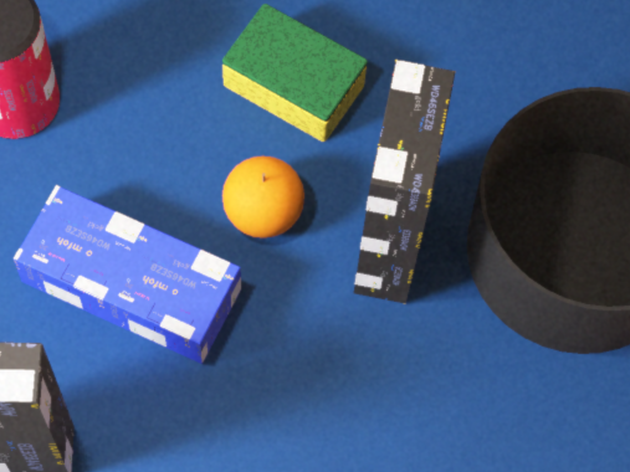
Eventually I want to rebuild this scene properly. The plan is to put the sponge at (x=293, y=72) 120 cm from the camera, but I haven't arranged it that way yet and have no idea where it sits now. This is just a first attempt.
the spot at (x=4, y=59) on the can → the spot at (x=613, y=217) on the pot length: 46 cm
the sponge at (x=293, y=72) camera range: 118.1 cm
